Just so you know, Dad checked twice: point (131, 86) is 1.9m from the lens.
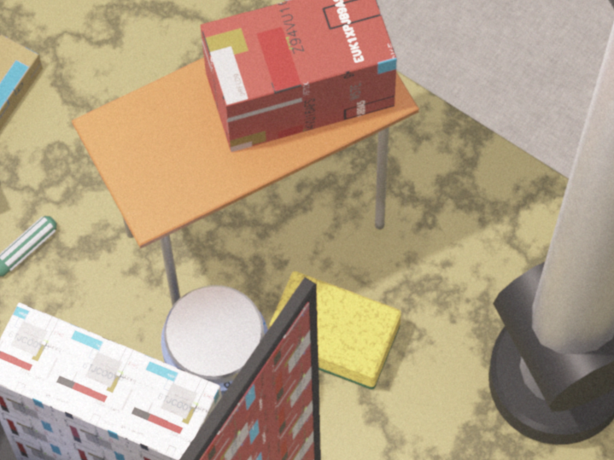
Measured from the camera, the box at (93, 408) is 1.6m away.
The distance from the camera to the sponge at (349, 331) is 1.8m.
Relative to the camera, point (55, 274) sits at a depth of 1.8m.
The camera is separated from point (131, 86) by 1.9m.
